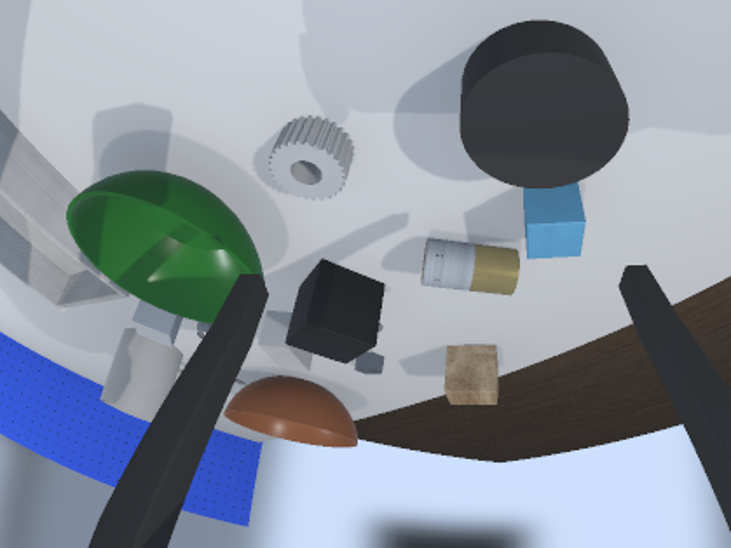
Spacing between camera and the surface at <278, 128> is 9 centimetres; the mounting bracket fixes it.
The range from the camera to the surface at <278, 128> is 9 centimetres.
